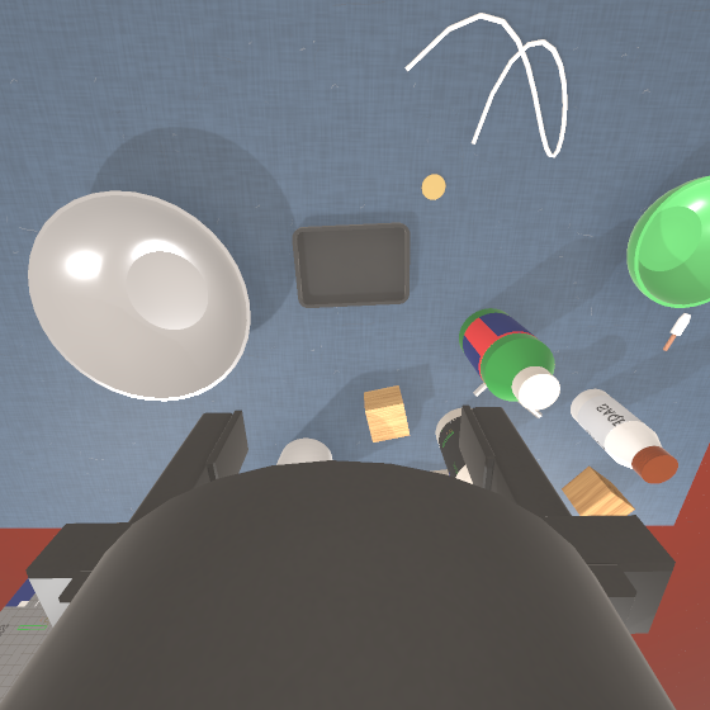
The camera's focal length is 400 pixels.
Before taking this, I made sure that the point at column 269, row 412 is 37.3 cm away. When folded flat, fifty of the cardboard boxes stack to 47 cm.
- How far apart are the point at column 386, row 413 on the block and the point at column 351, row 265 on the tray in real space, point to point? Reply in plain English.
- The segment joining the point at column 386, row 413 on the block and the point at column 351, row 265 on the tray has a length of 12.6 cm.
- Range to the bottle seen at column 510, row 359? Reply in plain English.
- Relative to the camera, the bottle seen at column 510, row 359 sits at a depth of 26.5 cm.
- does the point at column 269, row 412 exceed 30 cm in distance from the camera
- Yes
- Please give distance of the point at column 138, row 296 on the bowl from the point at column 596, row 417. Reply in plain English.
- Straight-line distance, the point at column 138, row 296 on the bowl to the point at column 596, row 417: 39.6 cm.
